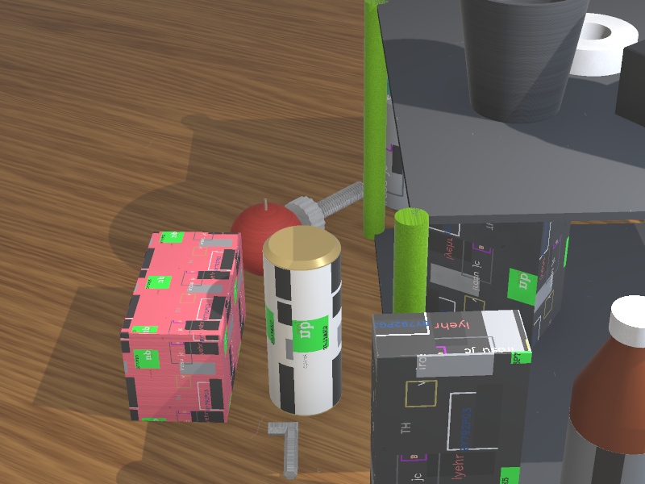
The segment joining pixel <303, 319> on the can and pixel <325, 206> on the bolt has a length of 26.6 cm.
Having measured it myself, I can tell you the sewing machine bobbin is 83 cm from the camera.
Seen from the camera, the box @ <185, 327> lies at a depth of 80.4 cm.
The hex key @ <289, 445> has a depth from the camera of 80.8 cm.
